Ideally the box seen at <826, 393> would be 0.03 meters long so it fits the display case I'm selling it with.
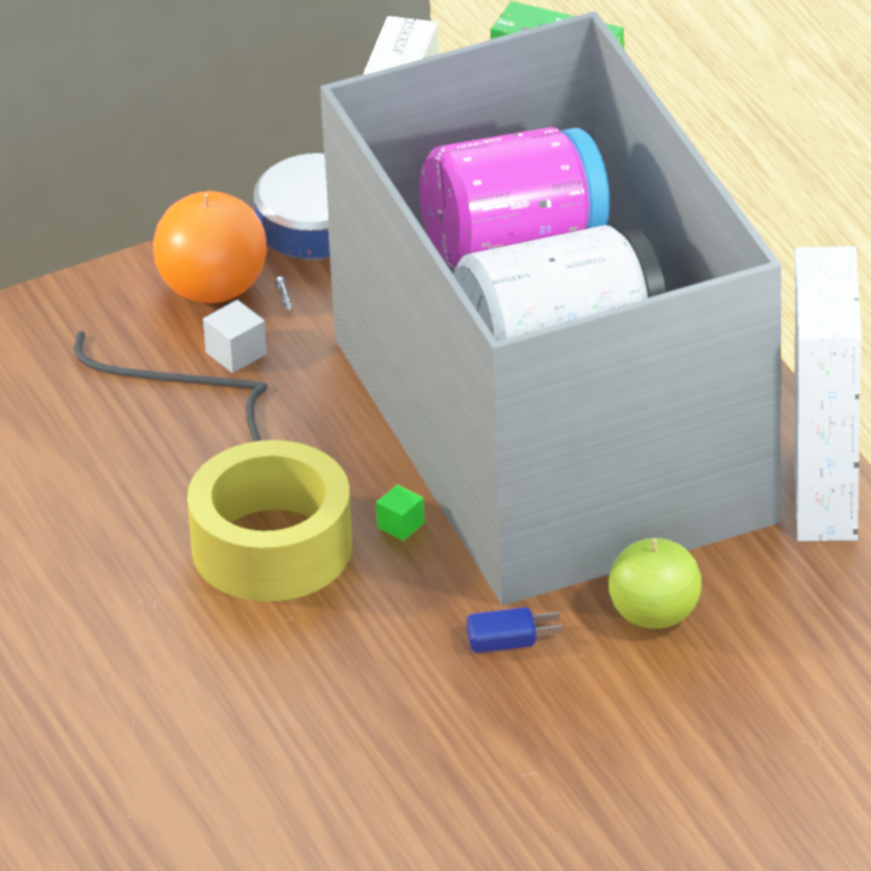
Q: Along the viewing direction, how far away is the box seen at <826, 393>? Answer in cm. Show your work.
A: Real size: about 19.7 cm
Edges: (826, 248), (826, 540)
Apparent size = 540 - 248 = 292 px
Focal length: about 5980 px
Distance = focal length * real size / apparent size = 5980 * 19.7 / 292 = 403.4 cm
